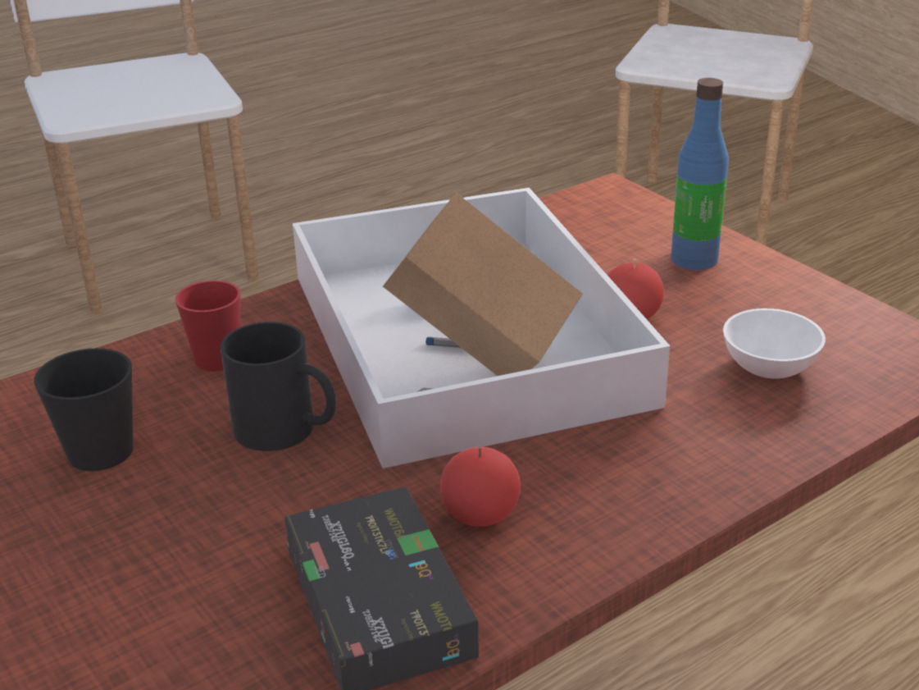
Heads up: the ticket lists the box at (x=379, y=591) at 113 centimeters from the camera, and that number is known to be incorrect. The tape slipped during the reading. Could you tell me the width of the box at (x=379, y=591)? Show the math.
Distance from the camera ≈ 98.6 cm
Edge pixels: (311, 613), (446, 562)
Size in the image = sqrt((446 - 311)^2 + (613 - 562)^2) = 144 px
Focal length ≈ 1220 px
True size = distance from the camera * size in the image / focal length = 98.6 * 144 / 1220 = 11.6 cm
